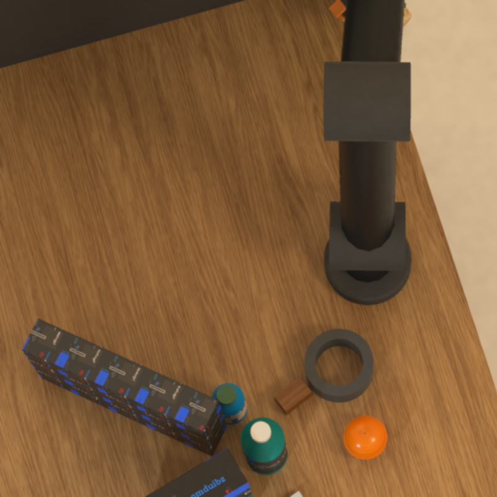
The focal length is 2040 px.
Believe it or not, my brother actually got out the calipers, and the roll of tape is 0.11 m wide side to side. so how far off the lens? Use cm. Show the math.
Physical span ≈ 11.0 cm, as given
Endpoints: (304, 365), (373, 365)
Span in the image = 373 − 304 = 69 px
Distance from the camera = focal length × physical span / span in the image = 2040 × 11.0 / 69 = 325.2 cm
